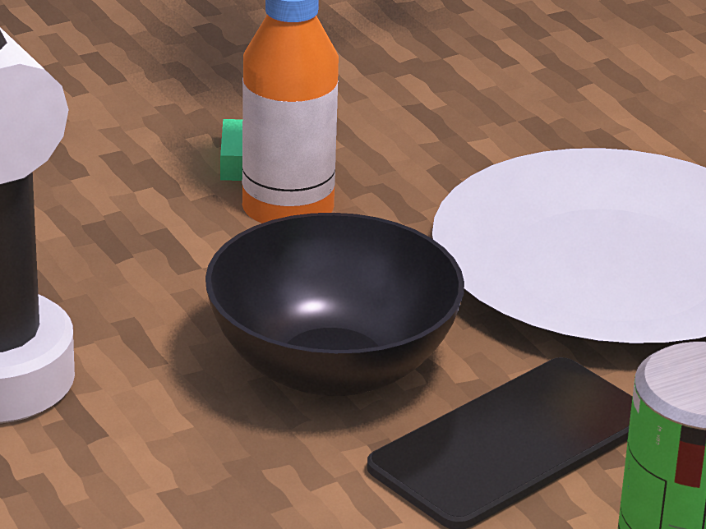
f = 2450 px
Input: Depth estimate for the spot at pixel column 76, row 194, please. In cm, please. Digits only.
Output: 146
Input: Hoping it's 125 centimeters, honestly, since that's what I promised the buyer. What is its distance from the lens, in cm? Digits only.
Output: 146
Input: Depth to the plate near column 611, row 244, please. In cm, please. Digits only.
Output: 142
